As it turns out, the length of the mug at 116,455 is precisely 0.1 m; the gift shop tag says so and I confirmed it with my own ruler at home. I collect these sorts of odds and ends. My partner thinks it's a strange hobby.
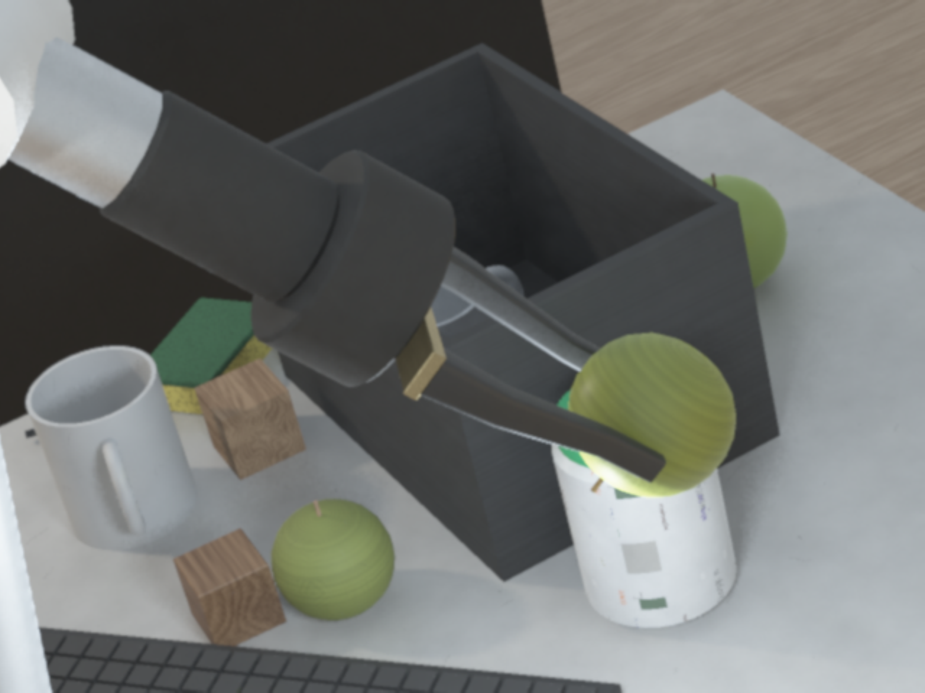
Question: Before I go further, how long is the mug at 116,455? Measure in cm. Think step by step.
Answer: Physical size: about 10.0 cm (your figure)
There's nothing to calculate: the length is 10.0 cm.
